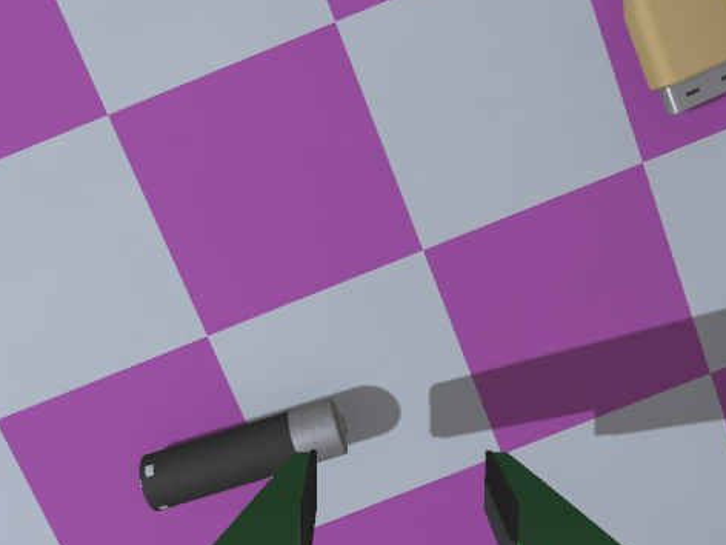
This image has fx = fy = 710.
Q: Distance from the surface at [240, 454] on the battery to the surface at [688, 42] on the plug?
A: ~14.2 centimeters
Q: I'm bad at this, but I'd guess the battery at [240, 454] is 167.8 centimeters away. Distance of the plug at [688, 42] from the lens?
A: ~16.2 centimeters
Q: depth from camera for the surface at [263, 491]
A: ~13.4 centimeters
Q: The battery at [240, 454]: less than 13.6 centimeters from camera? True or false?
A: False
